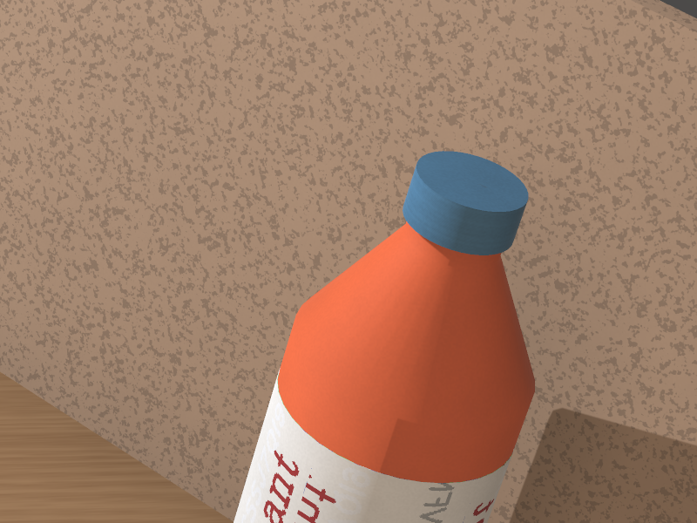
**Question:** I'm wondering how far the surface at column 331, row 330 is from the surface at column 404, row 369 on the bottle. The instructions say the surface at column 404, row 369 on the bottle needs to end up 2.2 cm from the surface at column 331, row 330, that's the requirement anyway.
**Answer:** 2.3 cm.

